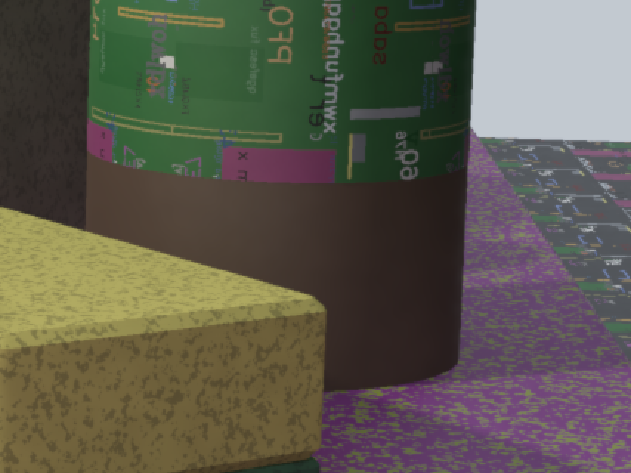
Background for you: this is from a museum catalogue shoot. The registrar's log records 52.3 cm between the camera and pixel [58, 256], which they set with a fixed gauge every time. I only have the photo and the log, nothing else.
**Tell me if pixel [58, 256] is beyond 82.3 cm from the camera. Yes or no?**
No

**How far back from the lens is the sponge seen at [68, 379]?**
46.5 cm

